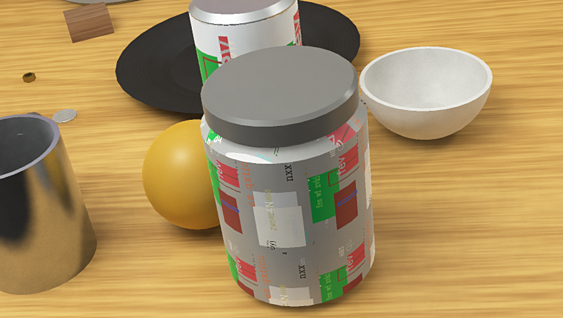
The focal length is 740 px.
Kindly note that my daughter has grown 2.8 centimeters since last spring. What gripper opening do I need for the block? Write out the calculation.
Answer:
Distance from the camera ≈ 70.8 cm
Opposite edges: (68, 27), (109, 16)
Apparent size = sqrt((109 - 68)^2 + (27 - 16)^2) = 42 px
Real size = distance from the camera * apparent size / focal length = 70.8 * 42 / 740 = 4.0 cm
